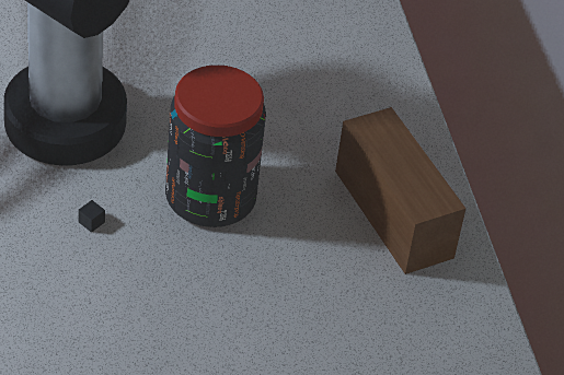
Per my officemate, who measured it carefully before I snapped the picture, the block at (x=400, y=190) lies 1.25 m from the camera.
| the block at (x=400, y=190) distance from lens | 1.25 m |
